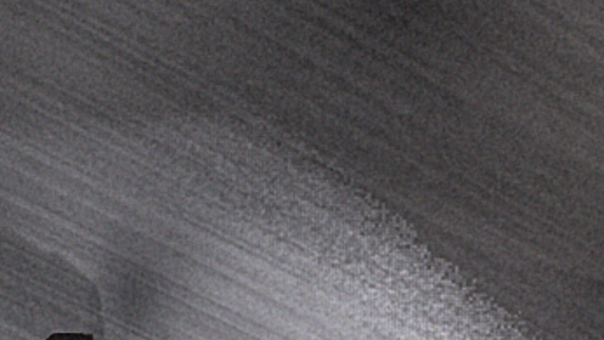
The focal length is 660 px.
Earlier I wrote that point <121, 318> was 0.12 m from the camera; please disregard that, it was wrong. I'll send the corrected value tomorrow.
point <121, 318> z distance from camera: 0.109 m.
